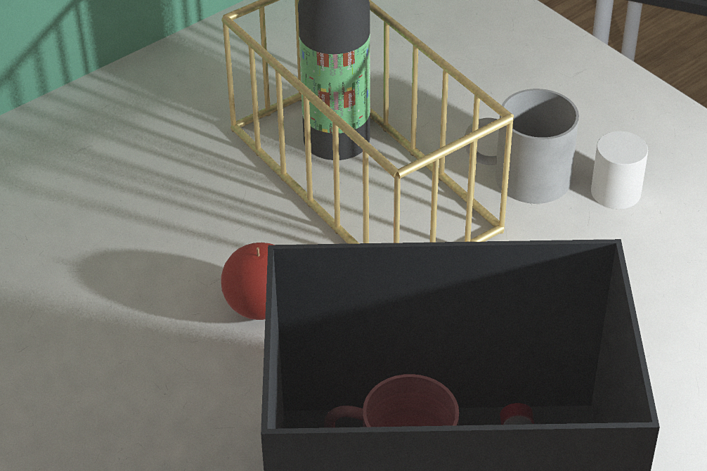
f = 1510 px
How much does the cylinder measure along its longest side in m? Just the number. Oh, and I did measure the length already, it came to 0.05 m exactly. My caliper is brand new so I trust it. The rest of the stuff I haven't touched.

0.05

